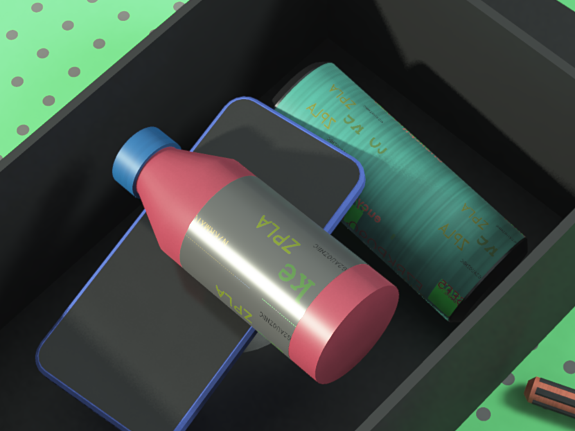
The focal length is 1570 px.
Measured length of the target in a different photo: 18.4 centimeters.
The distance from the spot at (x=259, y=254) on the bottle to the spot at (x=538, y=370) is 18 centimeters.
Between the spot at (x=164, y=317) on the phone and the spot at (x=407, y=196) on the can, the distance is 12.4 centimeters.
